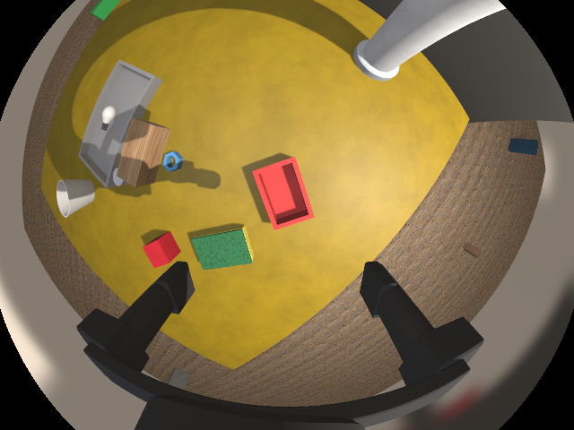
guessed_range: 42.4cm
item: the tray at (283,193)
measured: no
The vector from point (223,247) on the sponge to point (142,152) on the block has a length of 21.5cm.
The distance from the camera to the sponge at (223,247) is 30.6cm.
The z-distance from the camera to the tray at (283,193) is 31cm.
